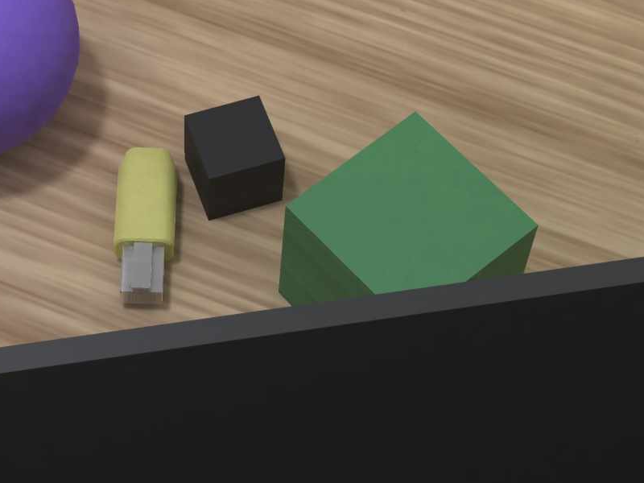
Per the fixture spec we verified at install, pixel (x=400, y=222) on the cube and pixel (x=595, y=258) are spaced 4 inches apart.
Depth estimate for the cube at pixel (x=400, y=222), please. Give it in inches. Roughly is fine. 25 inches
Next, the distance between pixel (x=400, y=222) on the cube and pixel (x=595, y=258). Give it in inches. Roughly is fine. 4 inches
